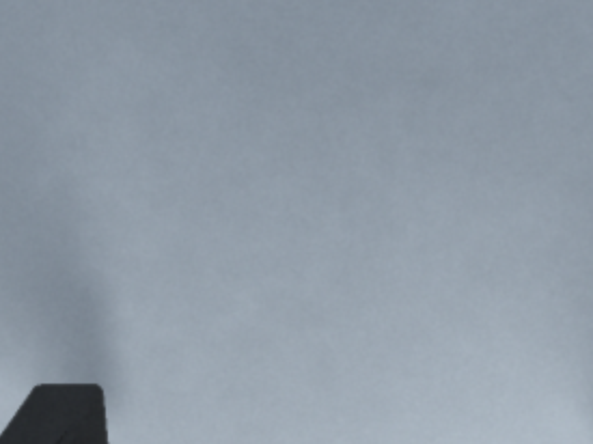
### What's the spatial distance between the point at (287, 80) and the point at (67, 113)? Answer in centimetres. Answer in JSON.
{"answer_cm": 2.9}

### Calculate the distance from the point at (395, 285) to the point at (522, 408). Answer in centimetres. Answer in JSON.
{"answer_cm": 2.7}

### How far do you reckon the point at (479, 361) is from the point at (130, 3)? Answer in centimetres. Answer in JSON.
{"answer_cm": 6.7}

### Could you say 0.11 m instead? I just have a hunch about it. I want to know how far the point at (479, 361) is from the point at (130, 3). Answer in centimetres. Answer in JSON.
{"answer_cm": 6.7}

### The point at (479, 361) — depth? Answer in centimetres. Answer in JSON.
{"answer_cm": 13.2}

